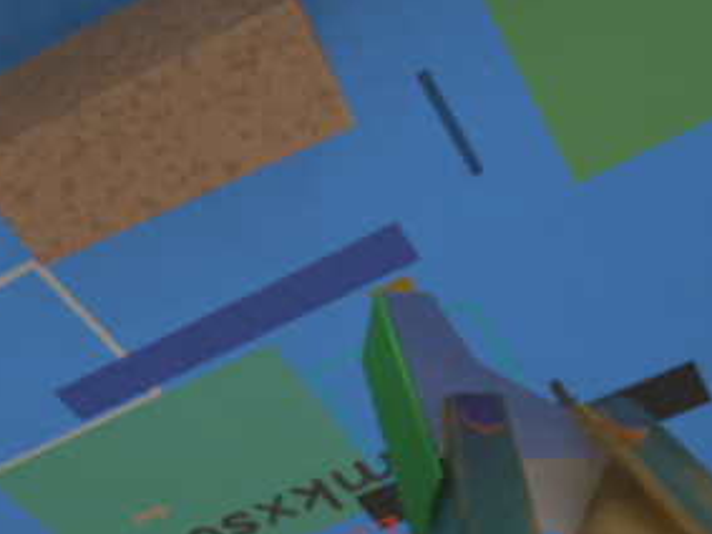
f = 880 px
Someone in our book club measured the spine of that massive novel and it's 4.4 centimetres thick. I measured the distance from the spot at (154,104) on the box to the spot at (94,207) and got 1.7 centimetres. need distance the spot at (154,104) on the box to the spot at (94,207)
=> 1.7 centimetres
